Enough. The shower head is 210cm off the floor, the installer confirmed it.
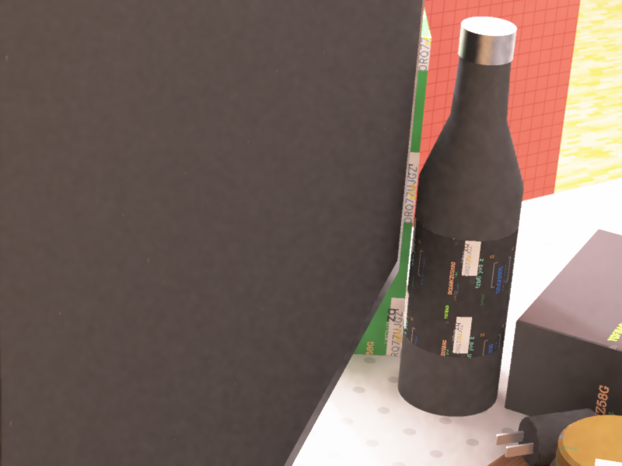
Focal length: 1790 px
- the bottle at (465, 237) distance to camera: 99cm
